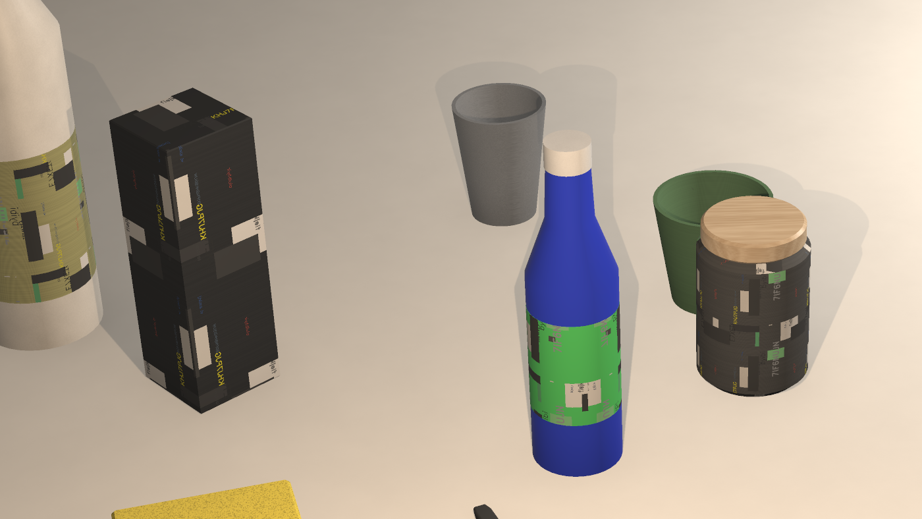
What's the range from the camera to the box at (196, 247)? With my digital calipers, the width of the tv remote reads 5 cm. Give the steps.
Real size: about 9.6 cm
Endpoints: (129, 260), (265, 240)
Size in pixels = sqrt((265 - 129)^2 + (260 - 240)^2) = 137 px
Focal length: about 2300 px
Distance from the camera = focal length * real size / size in pixels = 2300 * 9.6 / 137 = 161.2 cm
